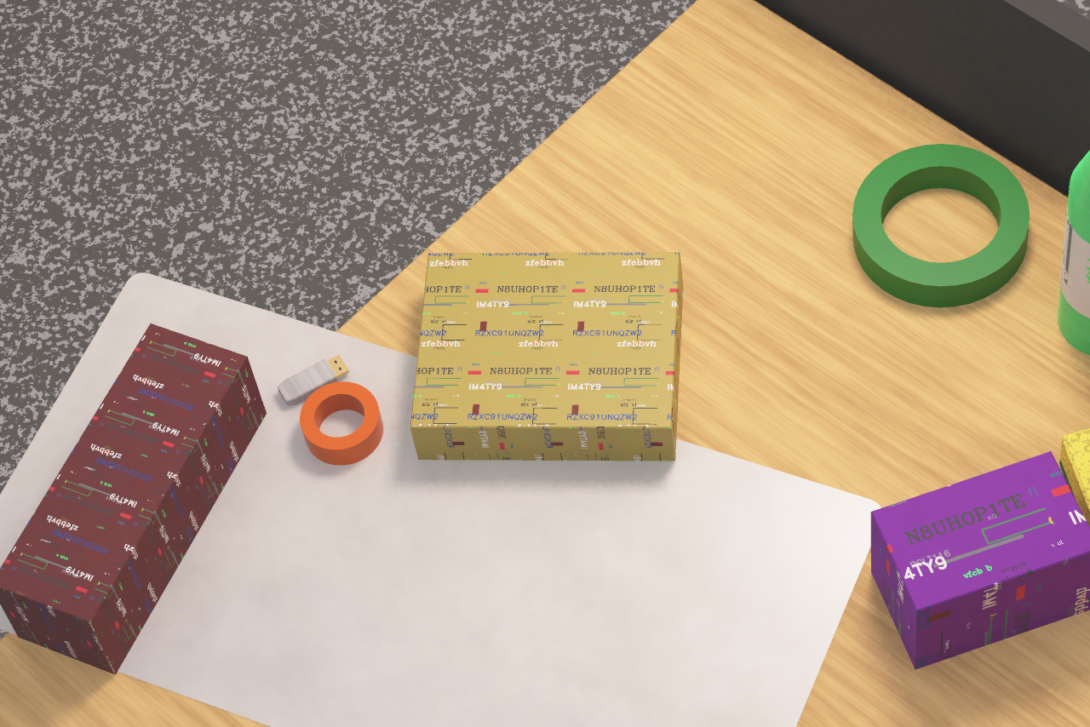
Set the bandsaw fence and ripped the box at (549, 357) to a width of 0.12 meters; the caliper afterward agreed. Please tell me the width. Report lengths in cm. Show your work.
Actual size = 12.0 cm, as given
Answer: 12.0 cm
